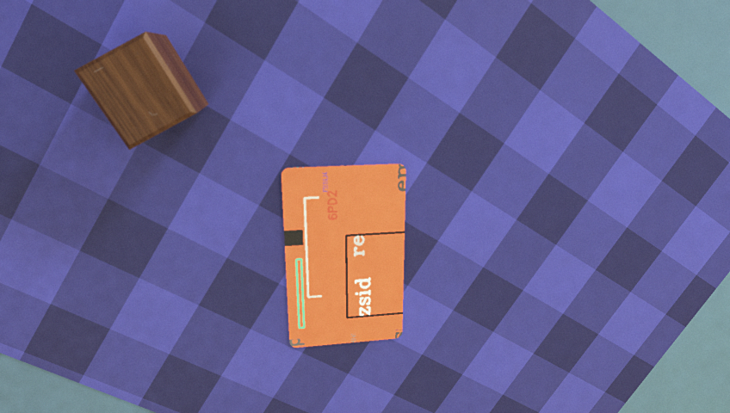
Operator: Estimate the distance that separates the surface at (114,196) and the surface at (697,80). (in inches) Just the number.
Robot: 10.4
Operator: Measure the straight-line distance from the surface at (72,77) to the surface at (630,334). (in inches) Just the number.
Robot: 11.3
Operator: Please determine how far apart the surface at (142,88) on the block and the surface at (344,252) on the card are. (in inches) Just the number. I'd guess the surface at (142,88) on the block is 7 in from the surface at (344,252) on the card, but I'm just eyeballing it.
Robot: 4.3
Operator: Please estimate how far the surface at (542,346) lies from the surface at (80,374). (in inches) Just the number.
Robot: 8.7
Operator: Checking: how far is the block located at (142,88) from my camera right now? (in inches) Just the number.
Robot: 6.5
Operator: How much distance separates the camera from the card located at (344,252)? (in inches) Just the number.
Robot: 9.1
